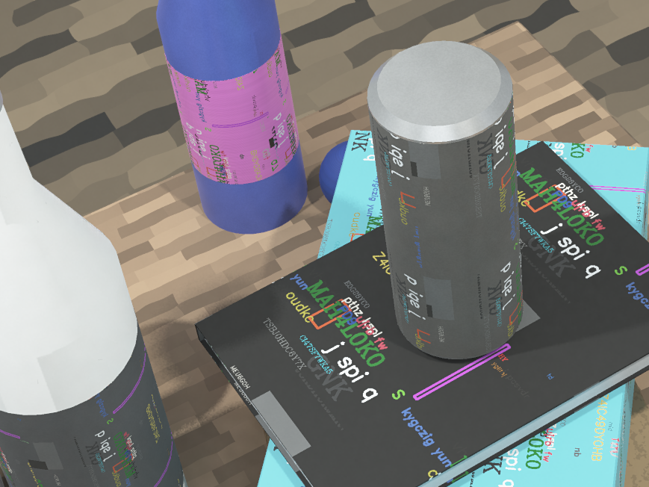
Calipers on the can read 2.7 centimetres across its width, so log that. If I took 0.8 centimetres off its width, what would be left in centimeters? 1.9 centimetres
